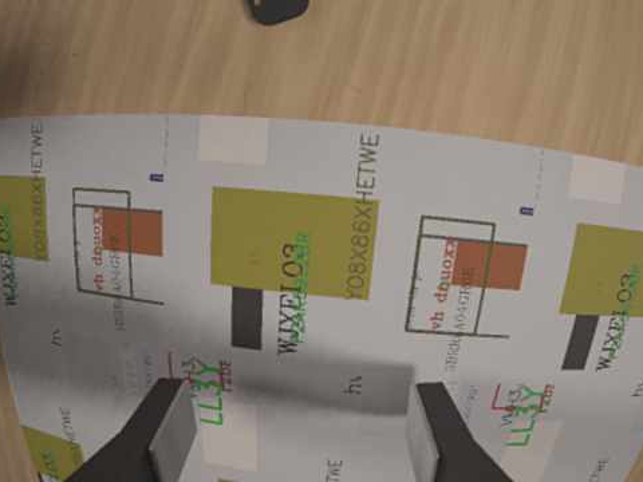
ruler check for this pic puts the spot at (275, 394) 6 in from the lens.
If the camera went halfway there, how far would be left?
That would be 3 in.
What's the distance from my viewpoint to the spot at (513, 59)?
The depth is 4.8 in.
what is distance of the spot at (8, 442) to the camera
That's 6.9 in.
